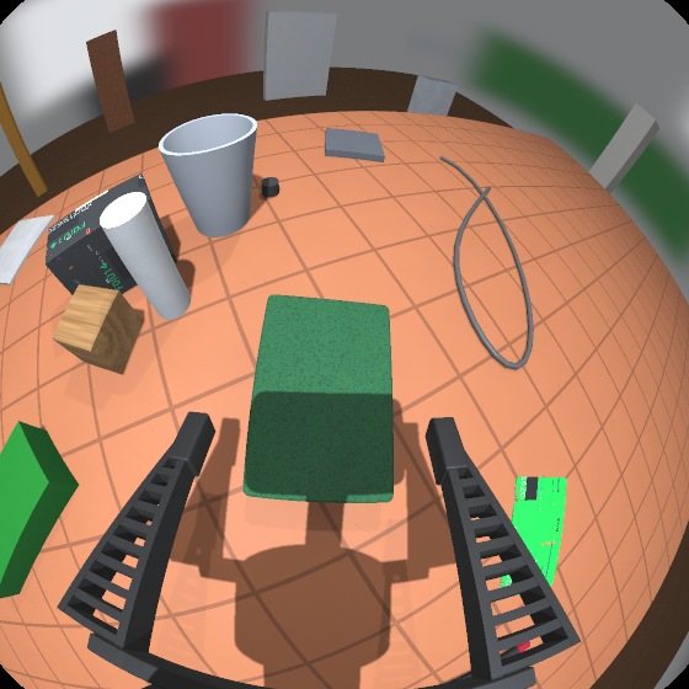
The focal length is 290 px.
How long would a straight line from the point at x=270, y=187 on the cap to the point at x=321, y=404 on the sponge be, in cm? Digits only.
19
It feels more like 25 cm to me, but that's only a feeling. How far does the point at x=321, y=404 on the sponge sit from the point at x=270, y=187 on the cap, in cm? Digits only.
19
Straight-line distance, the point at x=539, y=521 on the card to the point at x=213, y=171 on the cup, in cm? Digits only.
31
